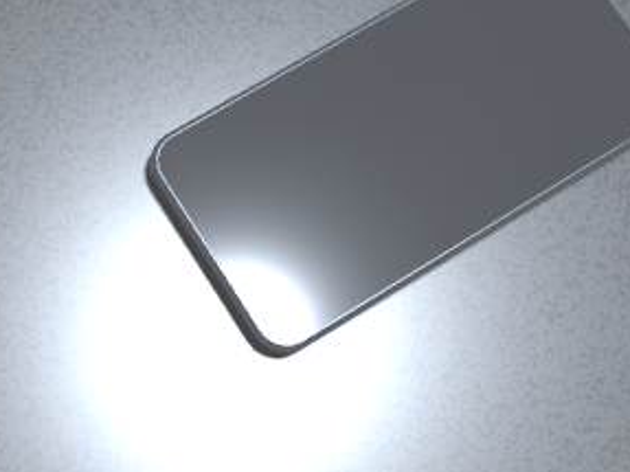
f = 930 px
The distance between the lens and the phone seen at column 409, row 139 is 267 millimeters.
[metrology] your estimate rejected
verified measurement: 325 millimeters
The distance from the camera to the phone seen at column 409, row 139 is 325 millimeters.
